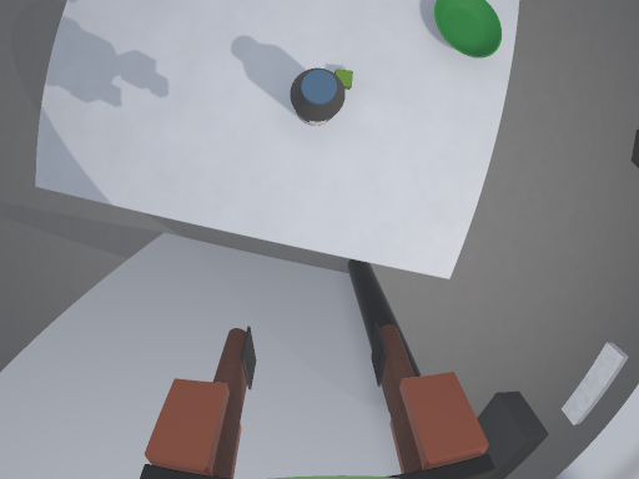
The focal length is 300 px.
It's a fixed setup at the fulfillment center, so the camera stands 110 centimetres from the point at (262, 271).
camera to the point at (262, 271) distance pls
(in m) 1.1 m
